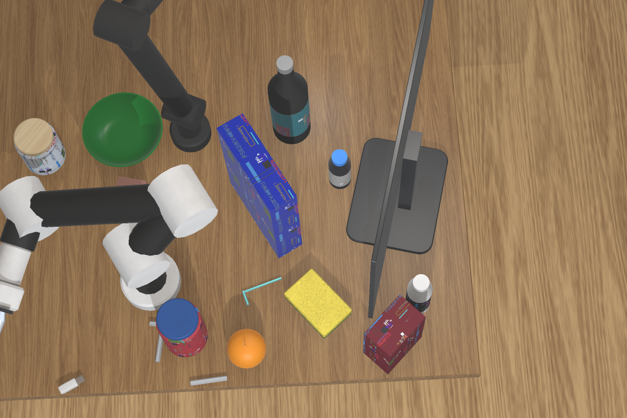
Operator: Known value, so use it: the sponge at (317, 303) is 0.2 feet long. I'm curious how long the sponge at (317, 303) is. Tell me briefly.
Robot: From what you told me, 0.2 feet.
